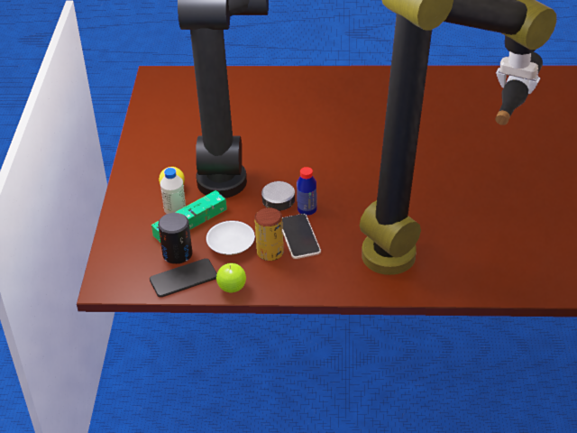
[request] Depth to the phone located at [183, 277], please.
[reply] 2.5m.
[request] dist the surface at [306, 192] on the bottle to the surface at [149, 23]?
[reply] 2.7m.
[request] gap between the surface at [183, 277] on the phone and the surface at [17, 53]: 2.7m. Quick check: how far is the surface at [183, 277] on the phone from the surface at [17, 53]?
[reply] 2.7m.
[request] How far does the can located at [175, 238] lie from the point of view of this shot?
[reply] 2.4m.
